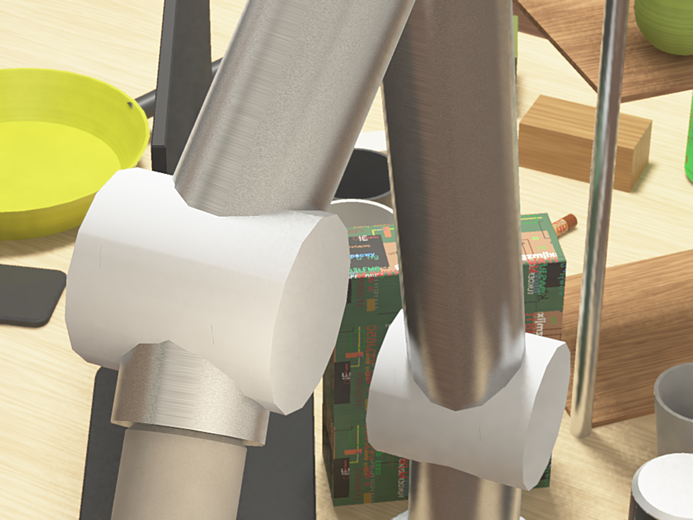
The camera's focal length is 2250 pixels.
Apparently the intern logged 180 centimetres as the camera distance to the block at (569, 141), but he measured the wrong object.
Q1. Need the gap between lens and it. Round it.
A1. 198 centimetres

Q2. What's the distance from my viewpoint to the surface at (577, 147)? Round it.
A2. 198 centimetres

